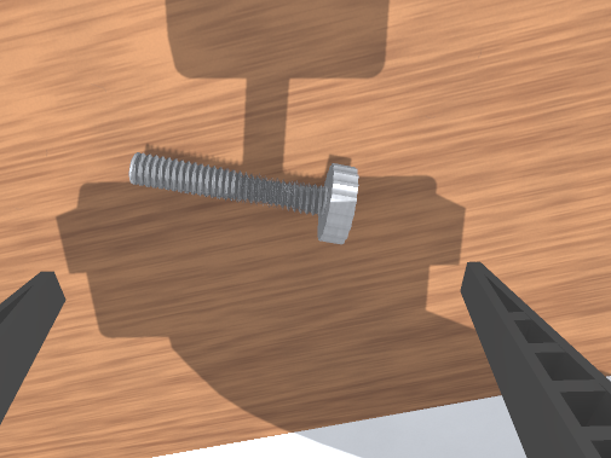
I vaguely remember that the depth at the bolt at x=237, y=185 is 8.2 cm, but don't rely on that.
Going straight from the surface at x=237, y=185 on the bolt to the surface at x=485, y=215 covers 10.1 cm.
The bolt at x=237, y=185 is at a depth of 15.3 cm.
